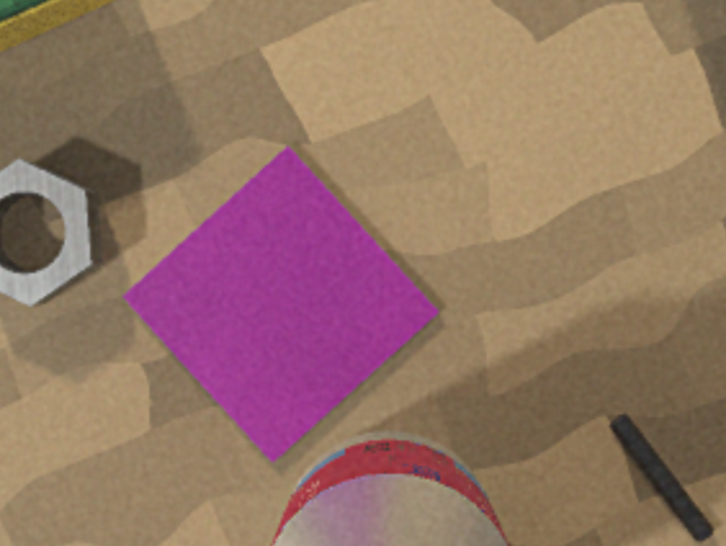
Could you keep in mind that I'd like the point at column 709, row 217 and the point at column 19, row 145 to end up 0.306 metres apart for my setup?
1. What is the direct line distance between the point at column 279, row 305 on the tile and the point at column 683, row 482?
My estimate is 0.091 metres.
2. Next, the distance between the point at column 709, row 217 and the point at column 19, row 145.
The distance is about 0.144 metres.
